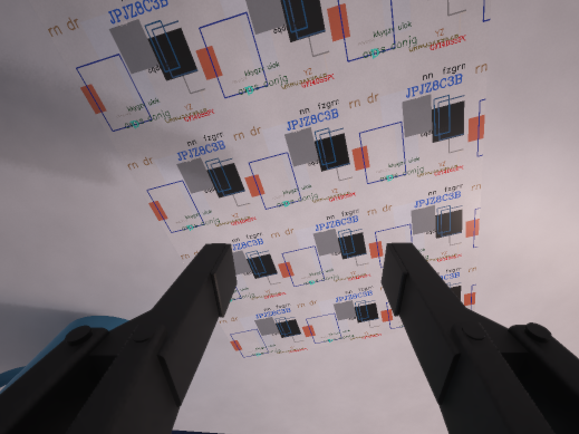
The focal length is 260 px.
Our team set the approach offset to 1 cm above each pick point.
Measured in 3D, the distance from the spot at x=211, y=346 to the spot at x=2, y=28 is 23.6 cm.
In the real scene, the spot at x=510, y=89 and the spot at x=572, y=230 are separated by 11.7 cm, point to point.
